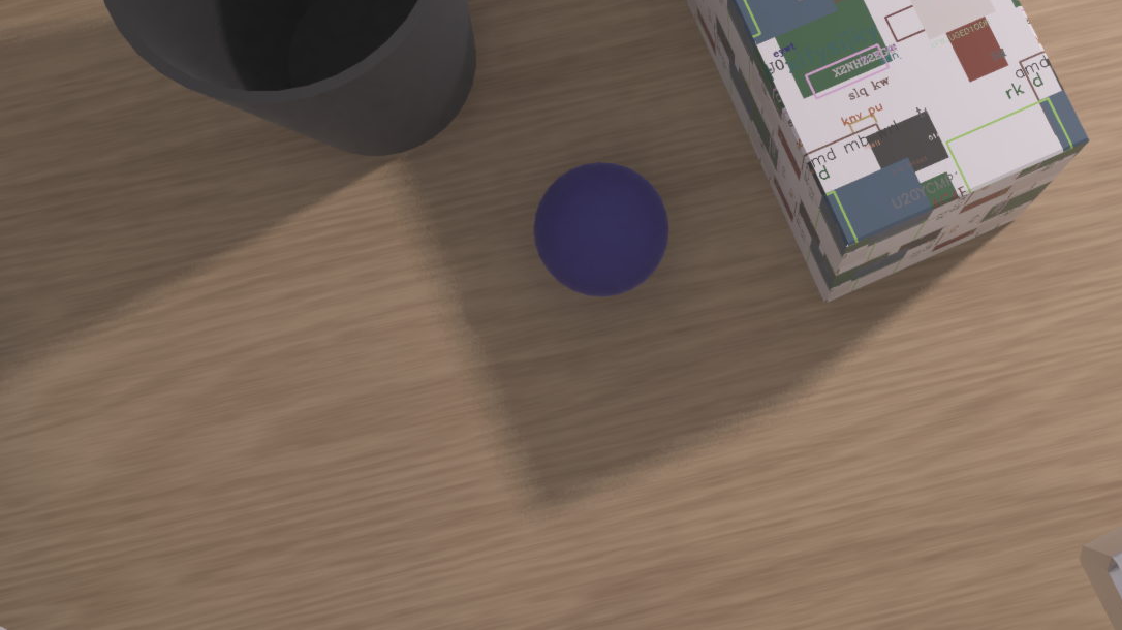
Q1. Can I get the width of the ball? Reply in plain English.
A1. The ball measures 3.8 cm across.

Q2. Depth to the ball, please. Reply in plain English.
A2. The depth at the ball is 41.4 cm.

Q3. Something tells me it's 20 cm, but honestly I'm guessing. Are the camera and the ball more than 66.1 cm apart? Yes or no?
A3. No

